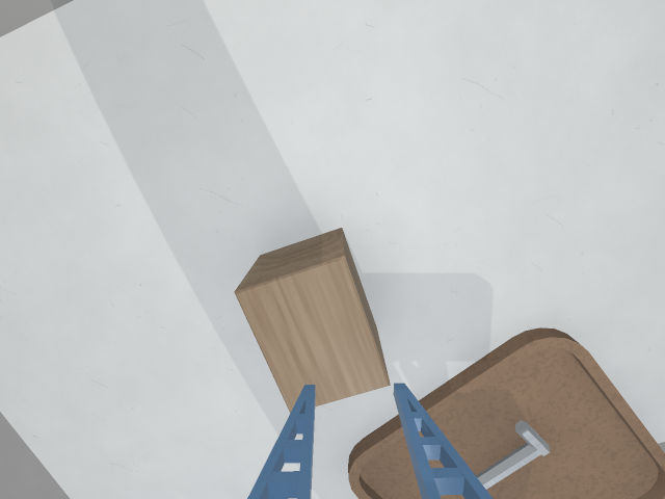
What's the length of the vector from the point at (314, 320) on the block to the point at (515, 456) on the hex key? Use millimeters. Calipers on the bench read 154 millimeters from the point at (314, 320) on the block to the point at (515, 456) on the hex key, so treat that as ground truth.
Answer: 154 millimeters
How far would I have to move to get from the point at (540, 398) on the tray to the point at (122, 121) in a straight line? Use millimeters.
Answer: approx. 246 millimeters
